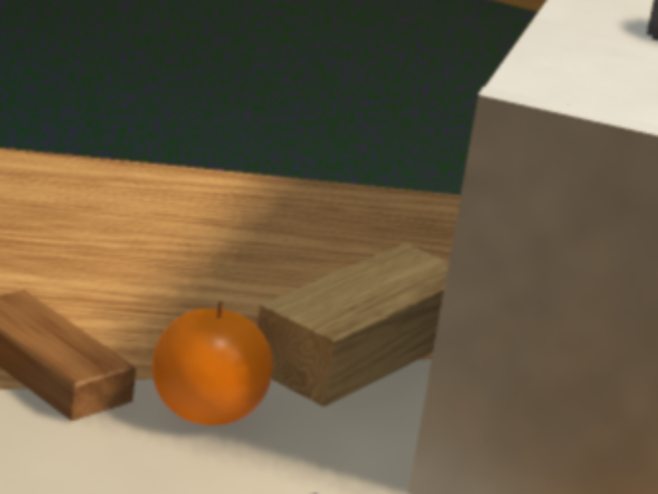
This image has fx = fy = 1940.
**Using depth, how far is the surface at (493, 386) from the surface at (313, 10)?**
around 332.3 cm

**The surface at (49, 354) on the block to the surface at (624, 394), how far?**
around 34.4 cm

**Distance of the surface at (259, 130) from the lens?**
around 363.5 cm

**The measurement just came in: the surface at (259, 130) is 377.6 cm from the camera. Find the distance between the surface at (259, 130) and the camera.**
377.6 cm

